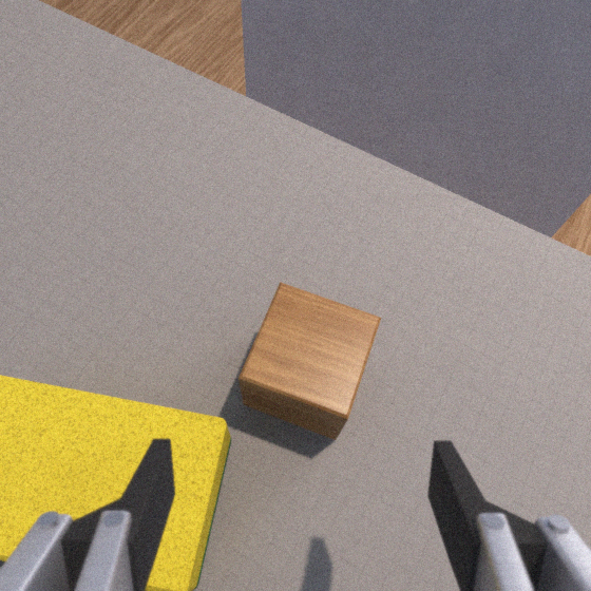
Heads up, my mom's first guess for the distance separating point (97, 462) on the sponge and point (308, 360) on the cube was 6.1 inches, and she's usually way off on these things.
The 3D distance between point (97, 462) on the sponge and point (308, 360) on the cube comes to 3.9 inches.
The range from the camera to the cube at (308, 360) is 9.3 inches.
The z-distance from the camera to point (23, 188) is 12.9 inches.
